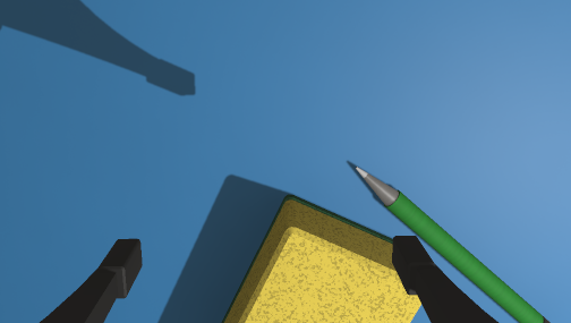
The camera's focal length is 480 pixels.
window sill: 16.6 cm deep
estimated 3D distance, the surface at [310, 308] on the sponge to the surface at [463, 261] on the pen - 7.9 cm.
